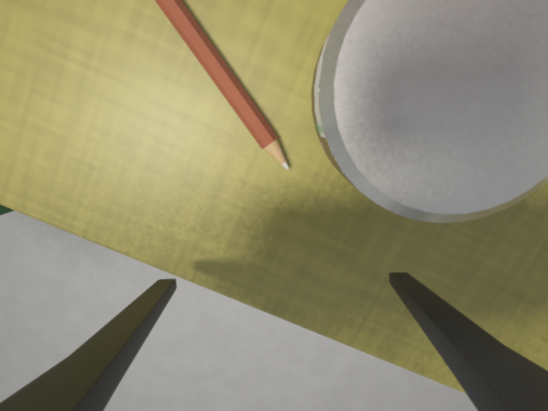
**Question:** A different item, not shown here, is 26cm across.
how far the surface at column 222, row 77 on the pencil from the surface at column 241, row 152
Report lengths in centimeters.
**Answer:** Around 3cm.

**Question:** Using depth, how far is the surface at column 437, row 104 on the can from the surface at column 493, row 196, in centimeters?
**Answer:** Estimated: 3.5cm.

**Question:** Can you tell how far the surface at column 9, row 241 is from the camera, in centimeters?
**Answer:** About 95.9cm.

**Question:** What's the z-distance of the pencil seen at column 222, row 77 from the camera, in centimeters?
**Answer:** Roughly 13.2cm.

